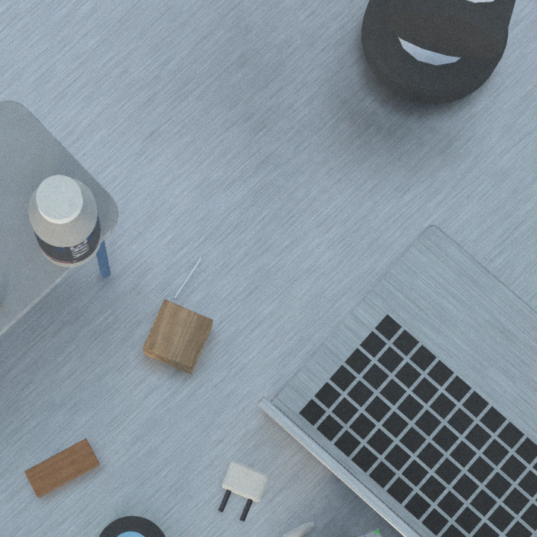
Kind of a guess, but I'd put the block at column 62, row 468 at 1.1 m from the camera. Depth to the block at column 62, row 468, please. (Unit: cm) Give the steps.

Physical size ≈ 5.6 cm
Edges: (31, 484), (92, 451)
Size in the image = sqrt((92 - 31)^2 + (484 - 451)^2) = 69 px
Focal length ≈ 1810 px
Distance = focal length * physical size / size in the image = 1810 * 5.6 / 69 = 146.9 cm
